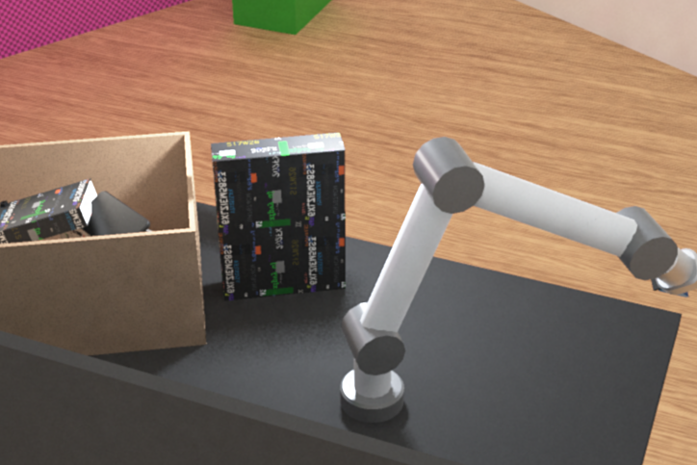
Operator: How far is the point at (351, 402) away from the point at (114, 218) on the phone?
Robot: 47.6 cm
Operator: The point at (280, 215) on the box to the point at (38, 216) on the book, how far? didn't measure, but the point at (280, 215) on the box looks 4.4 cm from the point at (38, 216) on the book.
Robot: 37.9 cm
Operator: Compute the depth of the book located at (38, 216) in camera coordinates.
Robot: 176.2 cm
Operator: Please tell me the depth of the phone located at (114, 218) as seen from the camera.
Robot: 176.6 cm
